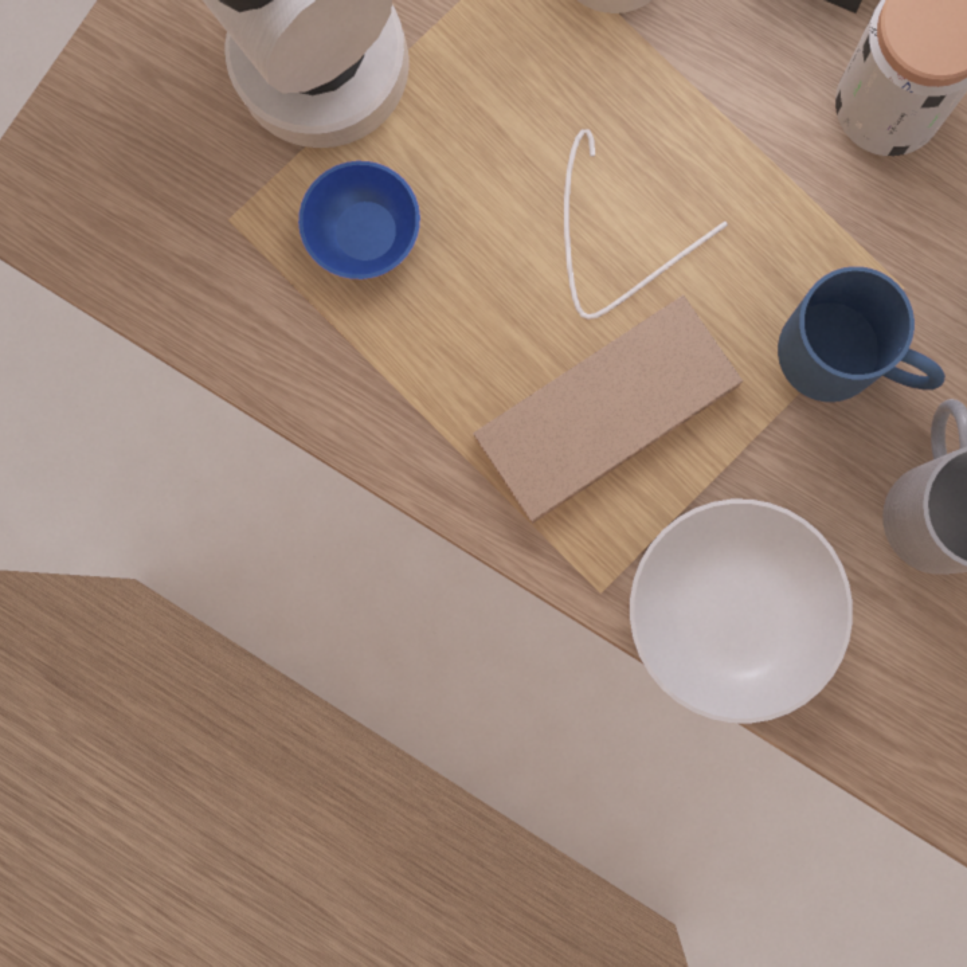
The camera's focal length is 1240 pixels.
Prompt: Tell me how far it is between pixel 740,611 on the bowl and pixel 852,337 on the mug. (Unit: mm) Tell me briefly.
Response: I get 213 mm.

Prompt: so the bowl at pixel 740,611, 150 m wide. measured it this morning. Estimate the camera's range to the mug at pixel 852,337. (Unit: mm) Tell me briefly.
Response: Roughly 894 mm from the viewpoint.

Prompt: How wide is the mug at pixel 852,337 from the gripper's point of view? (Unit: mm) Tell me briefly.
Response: About 93 mm.

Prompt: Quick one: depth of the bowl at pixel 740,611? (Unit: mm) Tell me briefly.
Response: I'd say 877 mm.

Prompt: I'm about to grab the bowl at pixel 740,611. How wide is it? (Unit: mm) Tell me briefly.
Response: I think there's been a mix-up: it looks like 151 mm, not 150 m.

